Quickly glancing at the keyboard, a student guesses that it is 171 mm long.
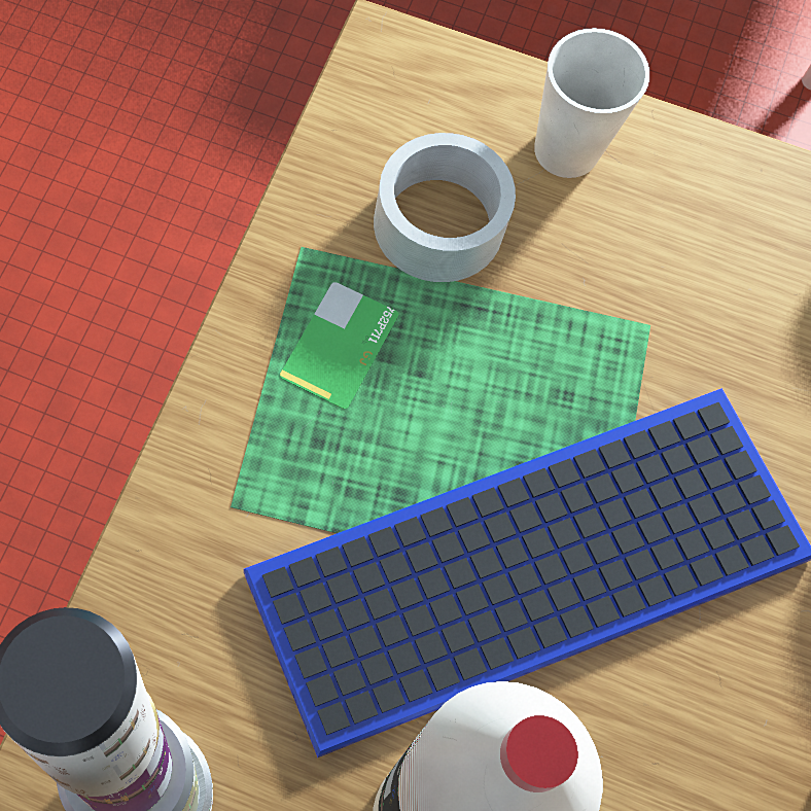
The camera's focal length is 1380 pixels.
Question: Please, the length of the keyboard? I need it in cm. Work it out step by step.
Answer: Depth ≈ 91.6 cm
Edge pixels: (279, 663), (767, 468)
Size in pixels = sqrt((767 - 279)^2 + (663 - 468)^2) = 526 px
Actual size = depth * size in pixels / focal length = 91.6 * 526 / 1380 = 34.9 cm
